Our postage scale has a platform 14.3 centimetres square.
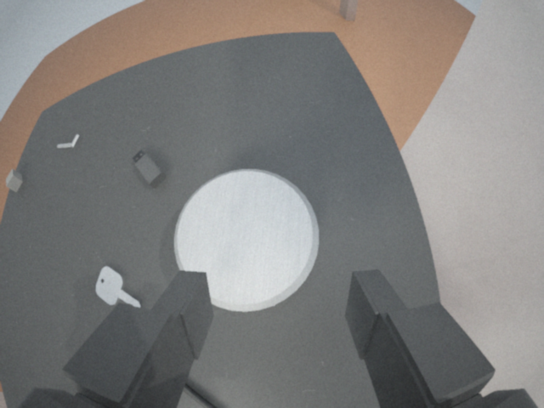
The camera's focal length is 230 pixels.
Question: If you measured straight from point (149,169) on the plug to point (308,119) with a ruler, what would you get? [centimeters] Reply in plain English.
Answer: I get 14.6 centimetres.

